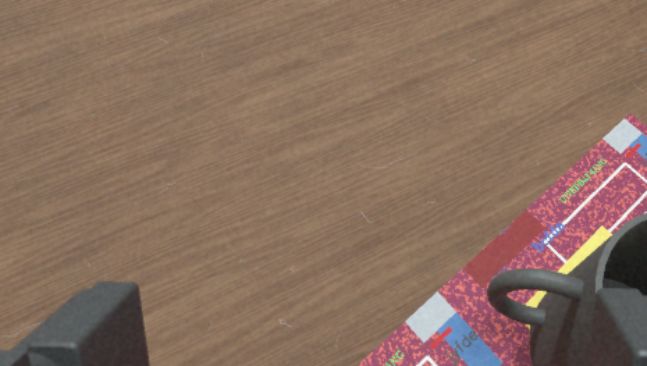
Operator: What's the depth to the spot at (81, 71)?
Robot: approx. 16.5 inches
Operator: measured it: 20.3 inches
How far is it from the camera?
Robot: 20.3 inches
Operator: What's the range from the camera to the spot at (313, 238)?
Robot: approx. 17 inches
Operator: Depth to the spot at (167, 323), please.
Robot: approx. 16.3 inches
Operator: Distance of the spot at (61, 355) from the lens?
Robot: approx. 4.8 inches
